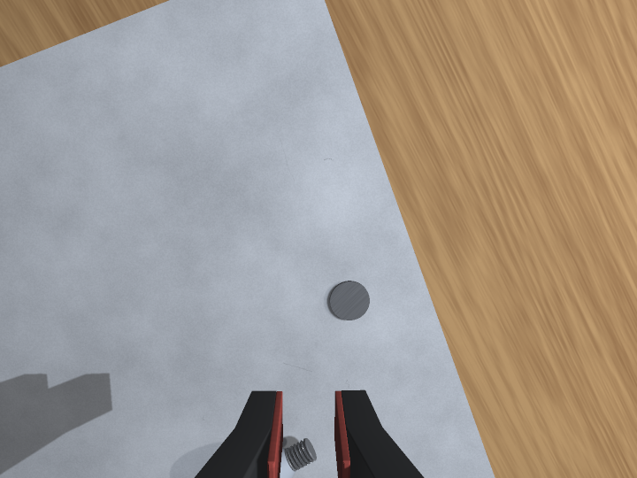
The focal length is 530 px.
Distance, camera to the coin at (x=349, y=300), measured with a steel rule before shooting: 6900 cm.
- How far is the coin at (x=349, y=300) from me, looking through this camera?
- It looks closer to 26.3 cm, so I'd double-check that 6900 cm.
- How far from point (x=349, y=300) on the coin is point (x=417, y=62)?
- 11.8 cm.
